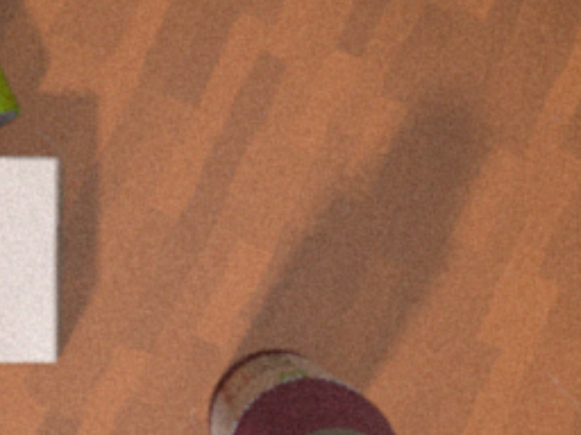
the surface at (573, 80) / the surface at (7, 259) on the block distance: 20.1 cm
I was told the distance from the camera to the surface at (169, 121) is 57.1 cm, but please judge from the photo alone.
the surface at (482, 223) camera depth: 32.9 cm
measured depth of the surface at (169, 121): 31.3 cm
